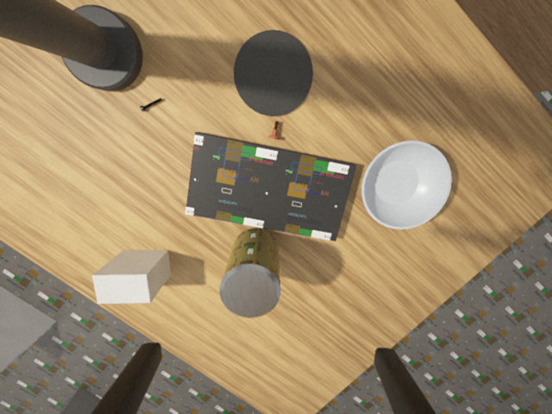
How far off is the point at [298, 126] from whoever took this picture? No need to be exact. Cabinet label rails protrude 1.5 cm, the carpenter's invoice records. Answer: 38 cm.
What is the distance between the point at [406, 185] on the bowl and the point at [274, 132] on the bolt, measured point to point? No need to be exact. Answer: 20 cm.
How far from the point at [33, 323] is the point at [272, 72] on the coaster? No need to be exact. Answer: 170 cm.
